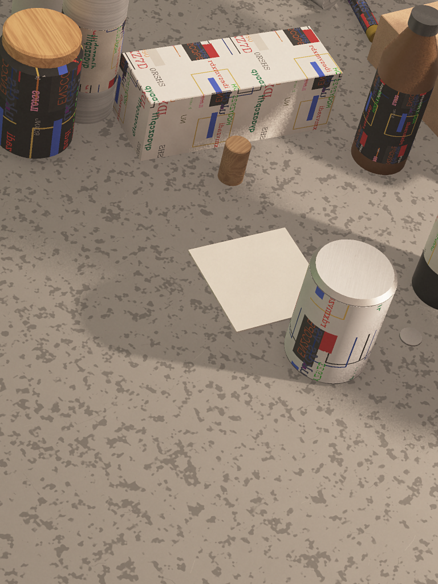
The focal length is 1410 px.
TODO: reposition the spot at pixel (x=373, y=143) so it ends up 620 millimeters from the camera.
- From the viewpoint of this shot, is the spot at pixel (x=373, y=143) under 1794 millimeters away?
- Yes.
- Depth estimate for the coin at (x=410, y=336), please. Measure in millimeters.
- The coin at (x=410, y=336) sits about 1258 millimeters away.
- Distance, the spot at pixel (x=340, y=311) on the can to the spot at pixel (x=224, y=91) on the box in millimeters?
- Around 296 millimeters, point to point.
